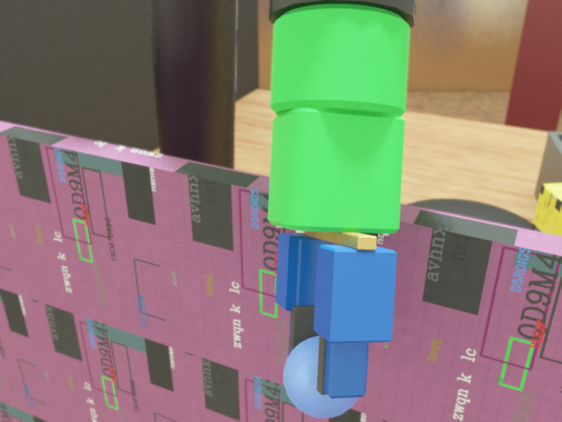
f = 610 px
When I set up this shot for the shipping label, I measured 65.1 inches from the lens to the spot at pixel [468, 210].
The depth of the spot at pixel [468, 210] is 65.1 inches.
